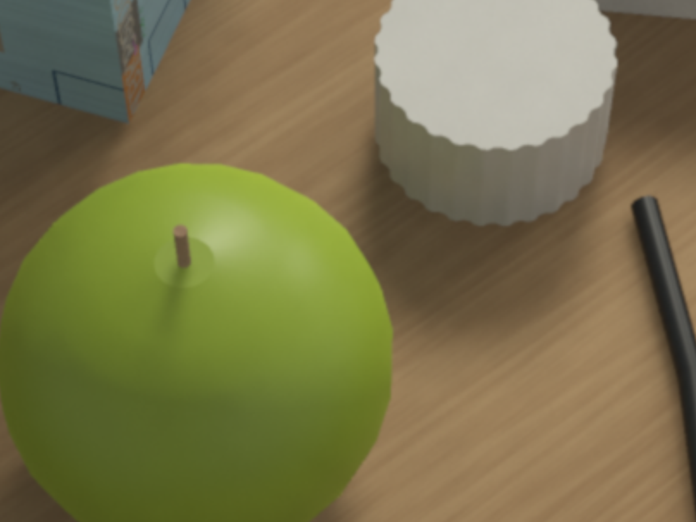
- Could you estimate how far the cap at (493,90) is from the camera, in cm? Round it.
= 48
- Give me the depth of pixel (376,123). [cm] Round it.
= 50
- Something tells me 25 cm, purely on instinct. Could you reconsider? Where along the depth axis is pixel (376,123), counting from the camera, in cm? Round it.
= 50
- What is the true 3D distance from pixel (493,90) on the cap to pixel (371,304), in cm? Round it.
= 7
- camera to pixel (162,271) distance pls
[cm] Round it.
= 41
